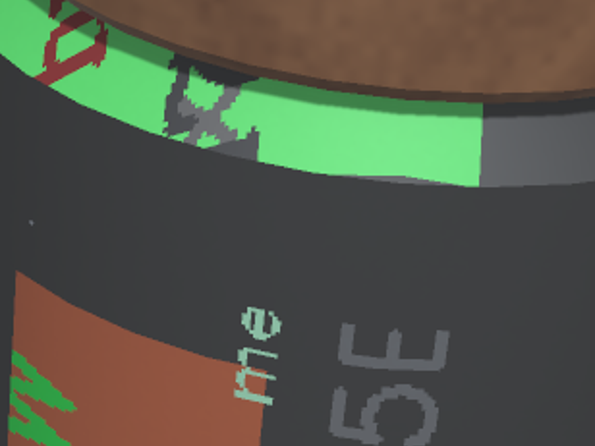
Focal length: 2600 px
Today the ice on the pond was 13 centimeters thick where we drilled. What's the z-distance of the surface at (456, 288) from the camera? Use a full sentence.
The camera depth at the surface at (456, 288) is 22.1 centimeters.

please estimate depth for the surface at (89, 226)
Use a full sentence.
The z-distance from the camera to the surface at (89, 226) is 22.8 centimeters.

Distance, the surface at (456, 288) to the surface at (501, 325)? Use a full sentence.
Taking depth into account, the surface at (456, 288) and the surface at (501, 325) are 0.6 centimeters apart.

